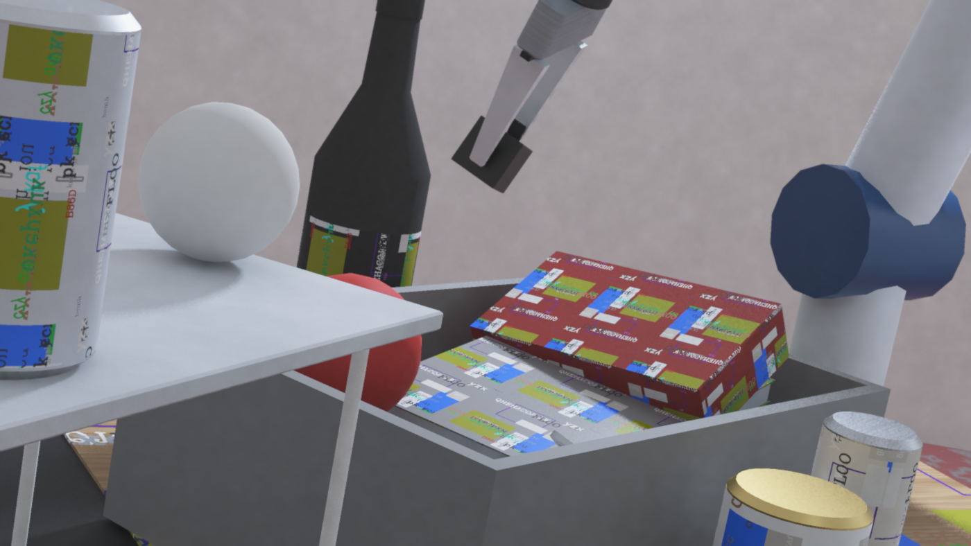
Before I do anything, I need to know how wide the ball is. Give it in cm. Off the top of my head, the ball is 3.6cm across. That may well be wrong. 6.3cm
